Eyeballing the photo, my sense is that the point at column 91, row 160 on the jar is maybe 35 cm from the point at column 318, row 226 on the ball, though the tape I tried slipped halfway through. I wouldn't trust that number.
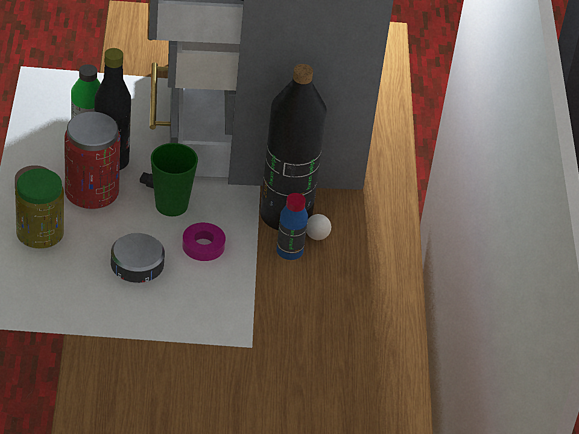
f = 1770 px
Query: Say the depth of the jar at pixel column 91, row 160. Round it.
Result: Roughly 284 cm.
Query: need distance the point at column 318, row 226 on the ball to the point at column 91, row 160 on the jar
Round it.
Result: Roughly 38 cm.
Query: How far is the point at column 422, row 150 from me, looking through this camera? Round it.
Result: Depth: 413 cm.
